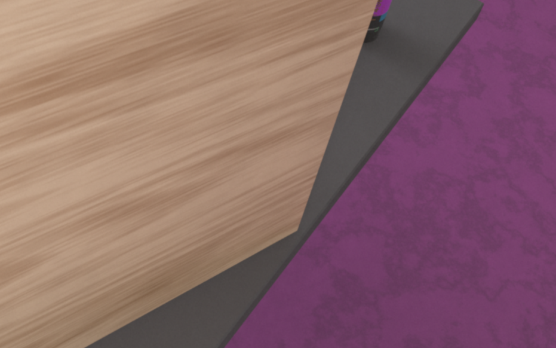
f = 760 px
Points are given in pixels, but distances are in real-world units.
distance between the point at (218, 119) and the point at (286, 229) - 21.9 centimeters
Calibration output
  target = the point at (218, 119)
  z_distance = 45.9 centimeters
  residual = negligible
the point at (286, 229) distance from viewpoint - 65.8 centimeters
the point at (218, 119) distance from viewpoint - 45.9 centimeters
